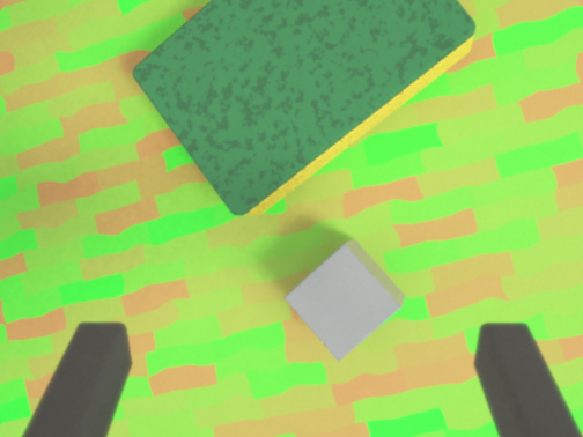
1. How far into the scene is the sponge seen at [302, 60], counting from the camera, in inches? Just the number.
9.1
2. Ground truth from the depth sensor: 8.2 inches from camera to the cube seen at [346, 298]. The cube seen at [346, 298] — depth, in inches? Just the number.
8.2
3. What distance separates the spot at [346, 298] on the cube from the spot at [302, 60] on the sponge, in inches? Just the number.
3.2
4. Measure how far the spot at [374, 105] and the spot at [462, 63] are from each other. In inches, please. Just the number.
1.7
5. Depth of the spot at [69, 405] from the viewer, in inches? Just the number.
4
